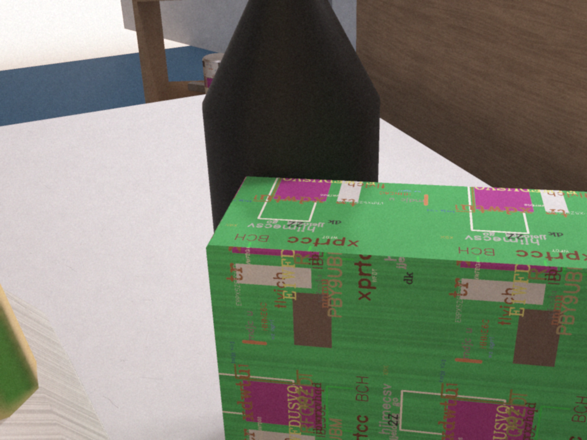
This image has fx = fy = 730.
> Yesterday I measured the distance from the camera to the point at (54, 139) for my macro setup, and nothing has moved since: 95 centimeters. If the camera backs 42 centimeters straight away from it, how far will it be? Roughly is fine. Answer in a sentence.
That comes to 137 centimeters.
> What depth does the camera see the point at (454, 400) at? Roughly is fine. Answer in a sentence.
The camera is 28 centimeters from the point at (454, 400).
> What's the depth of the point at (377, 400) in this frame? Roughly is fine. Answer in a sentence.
It's 29 centimeters away.
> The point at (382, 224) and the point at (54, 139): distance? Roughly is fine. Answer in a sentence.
I get 76 centimeters.
